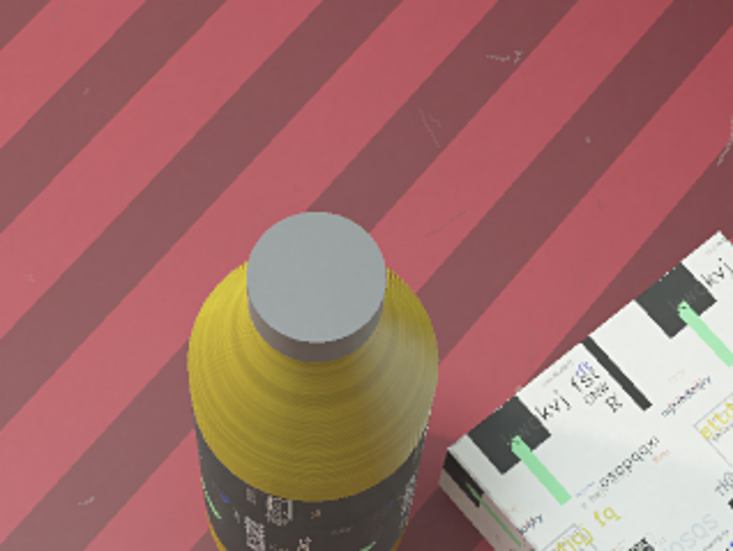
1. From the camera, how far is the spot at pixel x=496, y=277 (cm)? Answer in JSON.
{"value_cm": 64.5}
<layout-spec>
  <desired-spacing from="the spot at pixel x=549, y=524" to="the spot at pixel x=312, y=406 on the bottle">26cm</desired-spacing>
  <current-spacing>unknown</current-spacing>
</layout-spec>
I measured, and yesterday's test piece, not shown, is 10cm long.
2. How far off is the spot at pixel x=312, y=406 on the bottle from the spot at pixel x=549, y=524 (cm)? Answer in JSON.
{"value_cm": 12.9}
